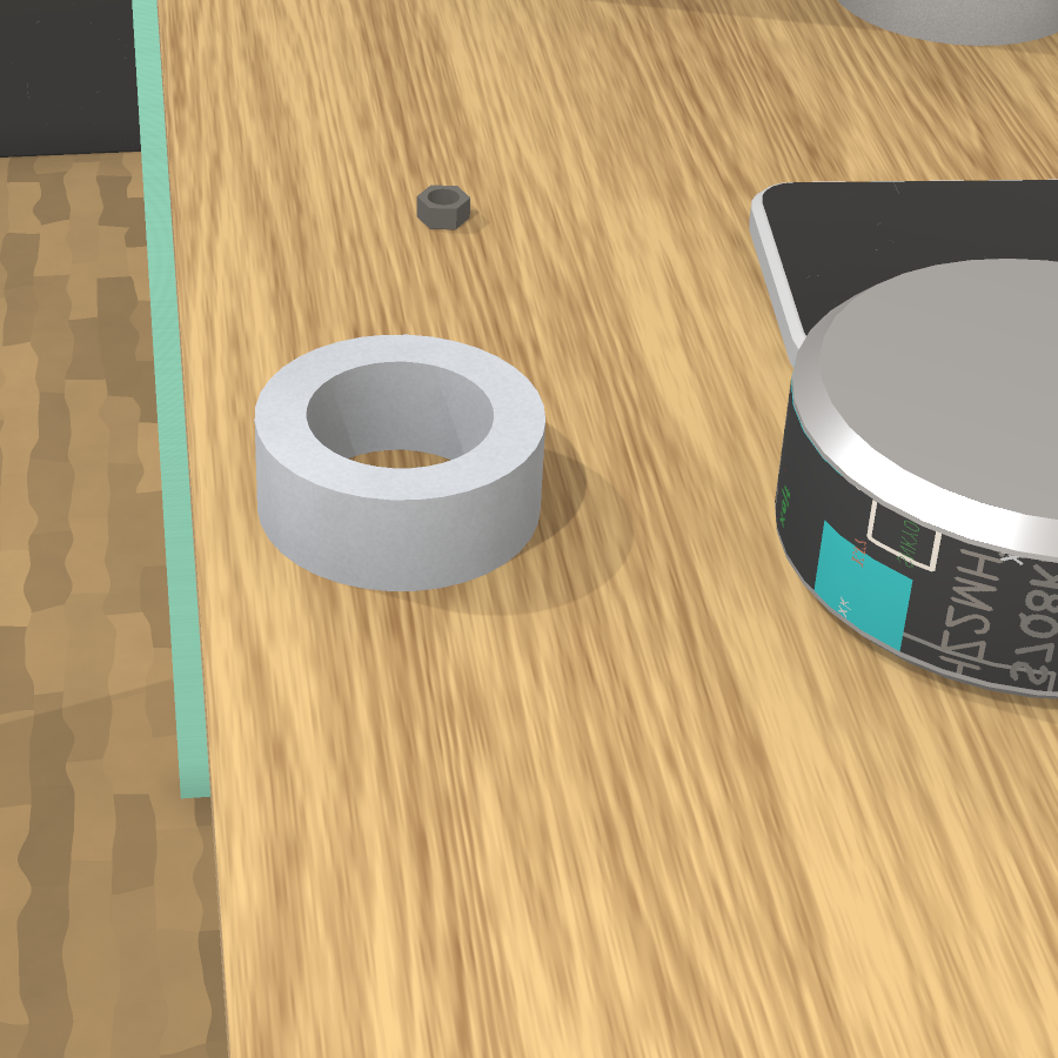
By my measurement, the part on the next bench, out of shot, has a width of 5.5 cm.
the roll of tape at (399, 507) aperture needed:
4.8 cm
